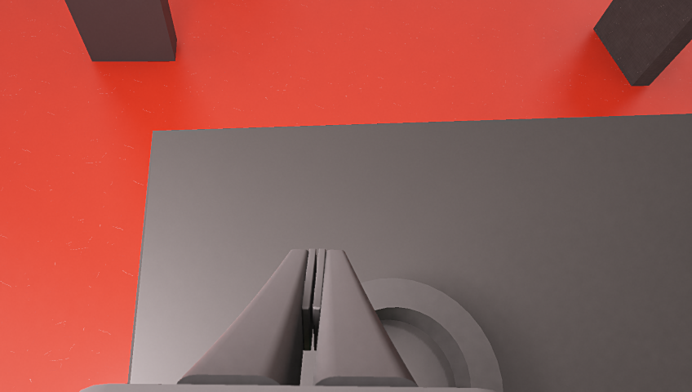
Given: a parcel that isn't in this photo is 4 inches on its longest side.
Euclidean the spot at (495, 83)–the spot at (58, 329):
61.9 inches.
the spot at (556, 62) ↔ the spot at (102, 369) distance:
73 inches.
